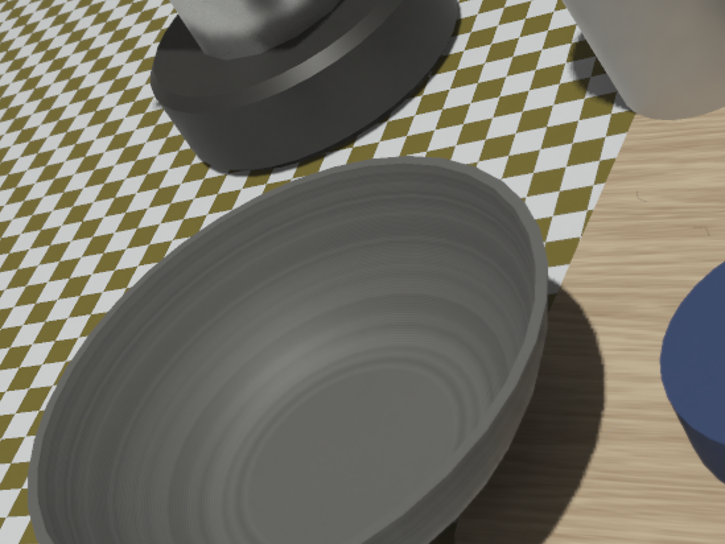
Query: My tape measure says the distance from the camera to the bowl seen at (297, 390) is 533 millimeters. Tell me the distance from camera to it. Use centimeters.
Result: 53.3
